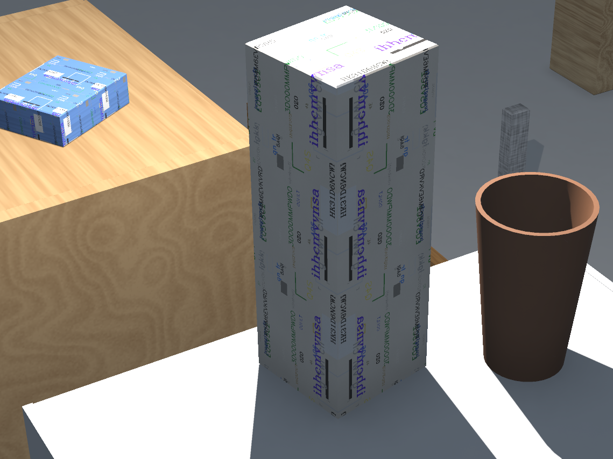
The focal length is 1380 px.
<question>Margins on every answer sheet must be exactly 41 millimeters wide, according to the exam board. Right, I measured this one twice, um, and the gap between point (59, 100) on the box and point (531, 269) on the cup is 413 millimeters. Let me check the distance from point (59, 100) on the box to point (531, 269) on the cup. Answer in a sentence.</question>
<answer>I get 413 millimeters.</answer>
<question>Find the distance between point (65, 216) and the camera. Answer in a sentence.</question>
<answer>The depth is 832 millimeters.</answer>
